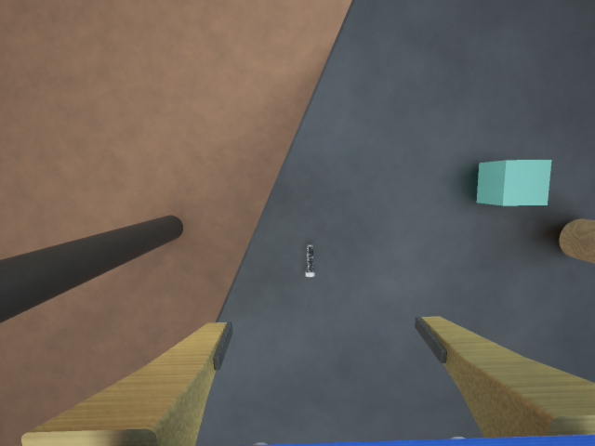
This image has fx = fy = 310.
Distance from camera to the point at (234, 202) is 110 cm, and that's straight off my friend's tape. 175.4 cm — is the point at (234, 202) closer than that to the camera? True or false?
True.
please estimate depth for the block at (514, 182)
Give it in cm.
19.1
